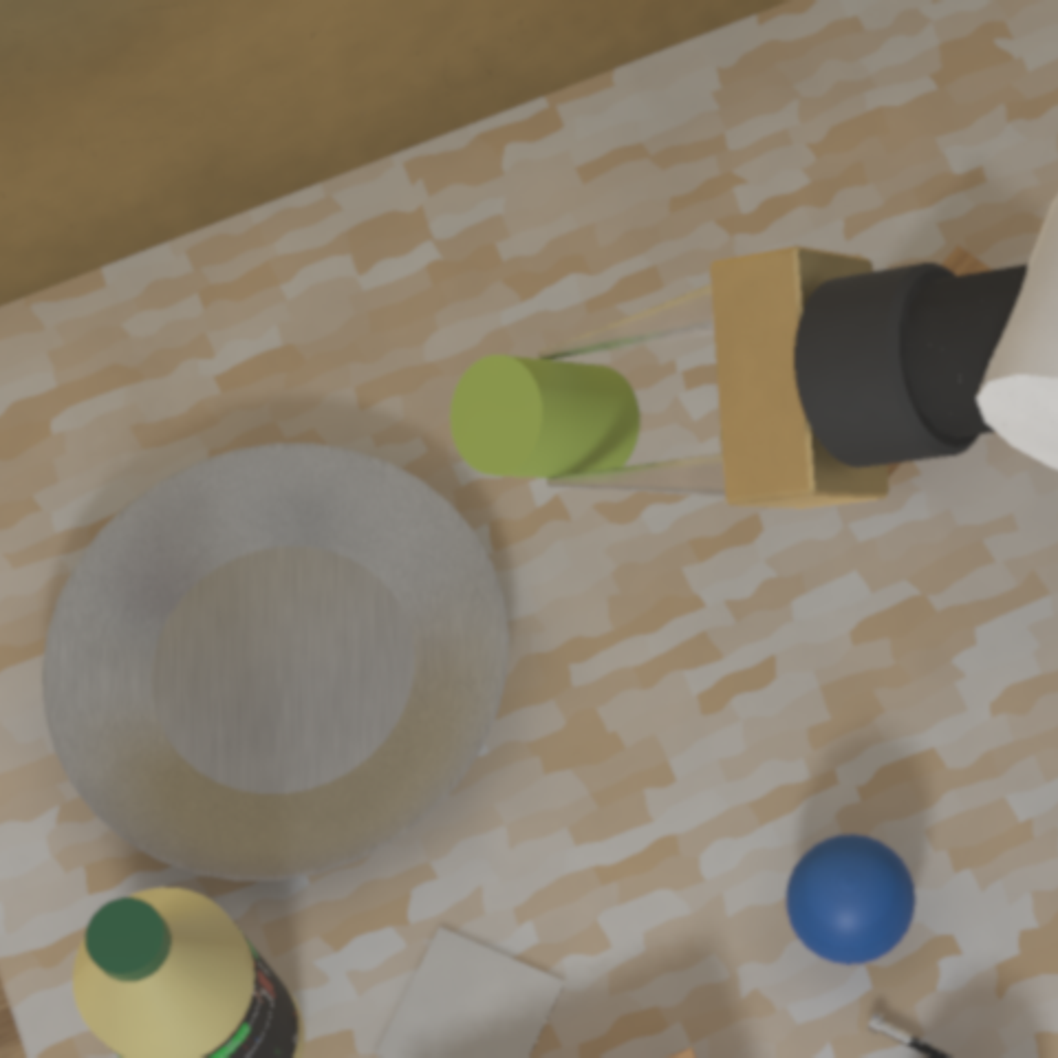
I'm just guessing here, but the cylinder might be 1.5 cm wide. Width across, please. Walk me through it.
Distance ~ 114.2 cm
Opposite edges: (541, 477), (548, 361)
Span in pixels = sqrt((548 - 541)**2 + (477 - 361)**2) = 116 px
Focal length ~ 2920 px
True span = distance * span in pixels / focal length = 114.2 * 116 / 2920 = 4.5 cm
